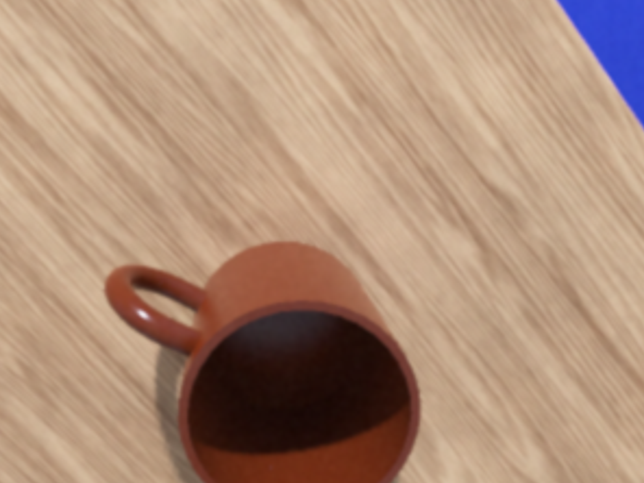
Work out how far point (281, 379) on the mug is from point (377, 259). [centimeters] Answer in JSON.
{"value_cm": 6.7}

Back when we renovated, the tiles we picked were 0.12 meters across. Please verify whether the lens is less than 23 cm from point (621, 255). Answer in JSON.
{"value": false}

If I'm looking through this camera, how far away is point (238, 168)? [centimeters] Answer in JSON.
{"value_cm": 29.2}

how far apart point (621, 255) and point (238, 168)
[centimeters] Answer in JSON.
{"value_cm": 16.8}

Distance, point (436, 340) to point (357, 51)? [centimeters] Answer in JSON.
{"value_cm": 12.8}

